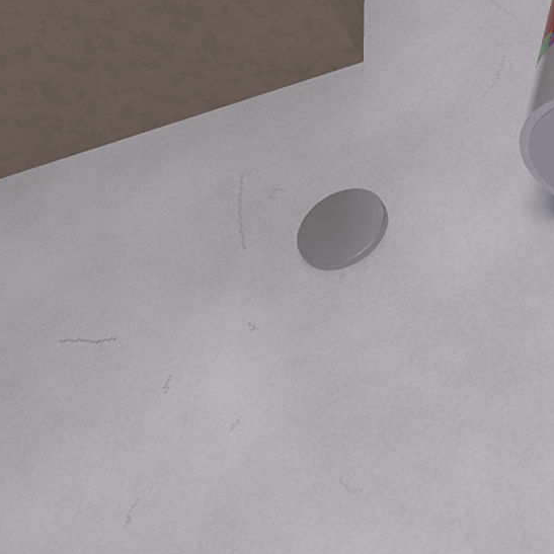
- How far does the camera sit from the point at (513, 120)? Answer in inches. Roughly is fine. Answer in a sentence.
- I'd say 10 inches.
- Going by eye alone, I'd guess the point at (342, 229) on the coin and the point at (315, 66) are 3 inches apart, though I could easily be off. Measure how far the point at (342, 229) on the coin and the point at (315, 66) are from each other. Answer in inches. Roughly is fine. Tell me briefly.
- Close to 2 inches.
